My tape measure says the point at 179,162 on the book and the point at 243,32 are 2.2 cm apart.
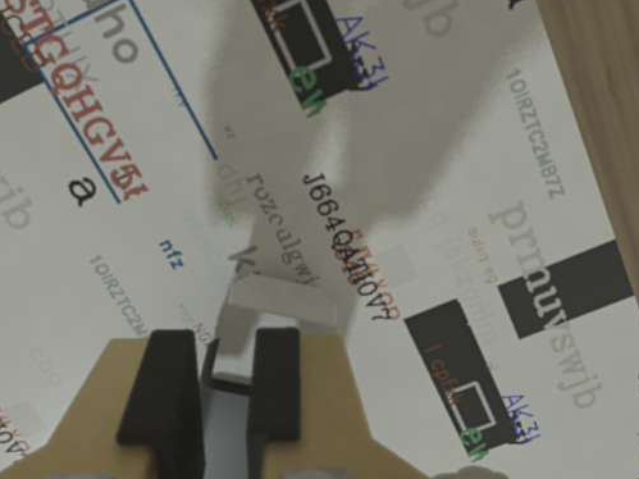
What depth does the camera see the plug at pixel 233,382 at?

Around 11.1 cm

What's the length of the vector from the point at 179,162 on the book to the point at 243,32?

2.2 cm

